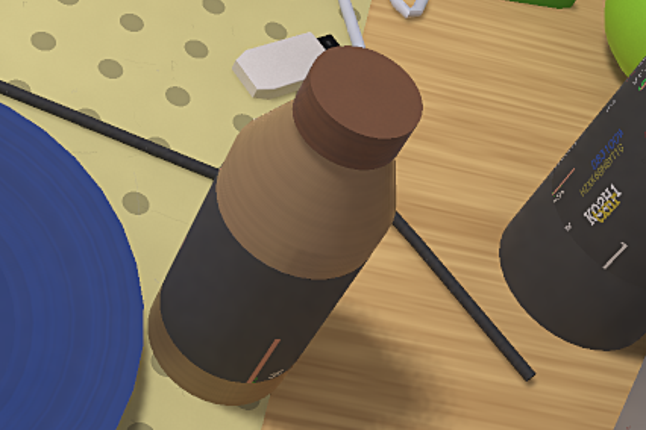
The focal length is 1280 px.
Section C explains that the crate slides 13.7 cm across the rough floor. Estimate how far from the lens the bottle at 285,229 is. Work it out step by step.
Real size ≈ 4.6 cm
Edge pixels: (211, 184), (362, 264)
Size in the image = √((362 - 211)² + (264 - 184)²) = 171 px
Depth = focal length · real size / size in the image = 1280 · 4.6 / 171 = 34.4 cm
